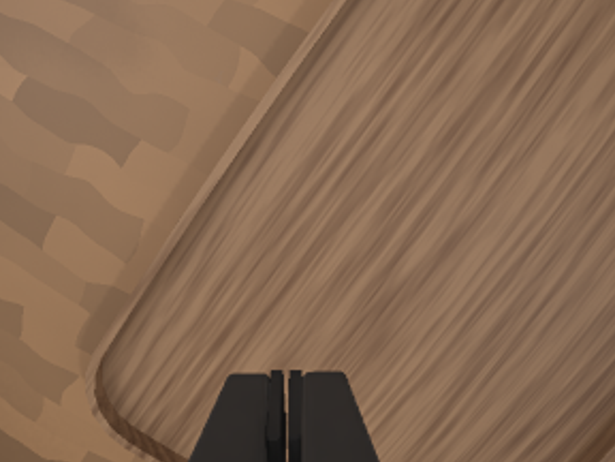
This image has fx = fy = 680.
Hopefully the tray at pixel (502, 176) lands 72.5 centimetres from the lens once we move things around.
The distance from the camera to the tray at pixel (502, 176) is 23.8 centimetres.
